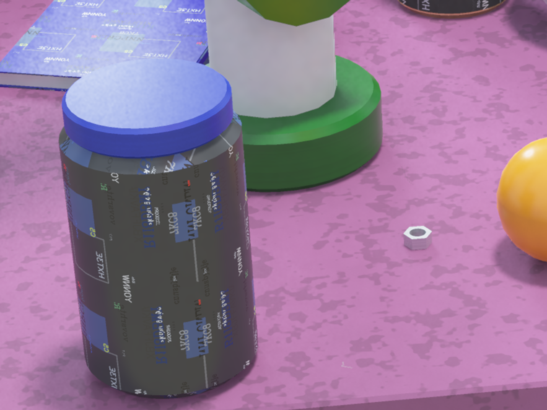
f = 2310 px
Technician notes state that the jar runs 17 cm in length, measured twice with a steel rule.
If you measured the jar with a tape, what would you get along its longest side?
17 cm.
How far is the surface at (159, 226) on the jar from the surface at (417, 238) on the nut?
I get 21.7 cm.
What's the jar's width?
8.8 cm wide.
